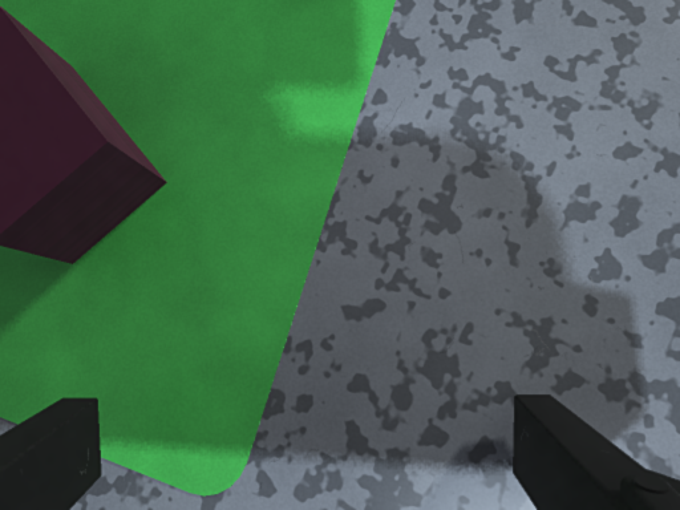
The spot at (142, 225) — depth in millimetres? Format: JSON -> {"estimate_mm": 153}
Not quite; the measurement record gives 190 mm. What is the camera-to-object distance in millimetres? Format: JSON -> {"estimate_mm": 190}
